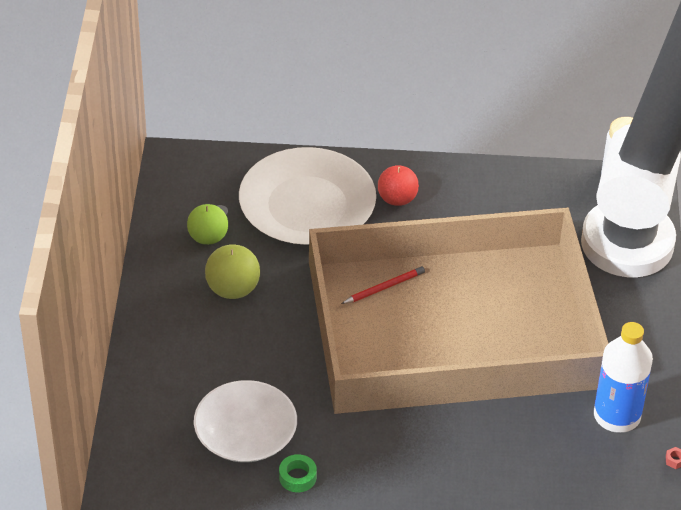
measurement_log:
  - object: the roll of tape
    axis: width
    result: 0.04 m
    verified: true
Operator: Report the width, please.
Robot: 0.04 m
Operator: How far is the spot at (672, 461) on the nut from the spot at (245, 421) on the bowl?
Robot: approximately 0.48 m
